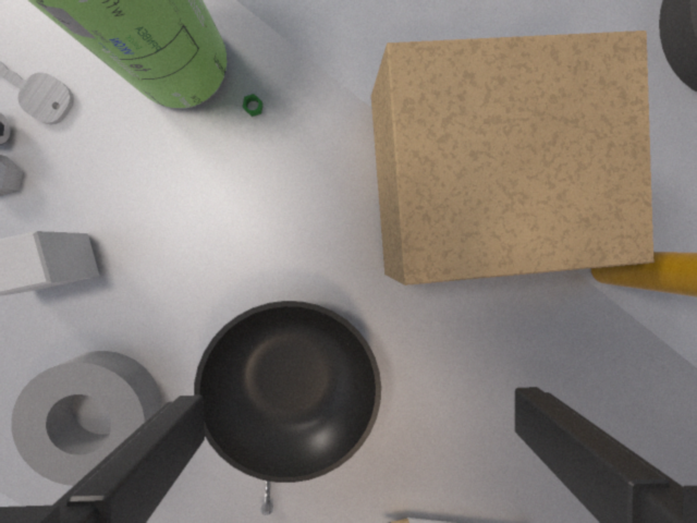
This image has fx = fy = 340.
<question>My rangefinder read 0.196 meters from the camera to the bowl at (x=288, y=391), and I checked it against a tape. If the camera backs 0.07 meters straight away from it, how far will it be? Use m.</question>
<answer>0.266 meters</answer>
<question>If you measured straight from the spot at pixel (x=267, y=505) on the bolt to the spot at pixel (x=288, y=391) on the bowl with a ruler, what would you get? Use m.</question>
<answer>0.068 meters</answer>
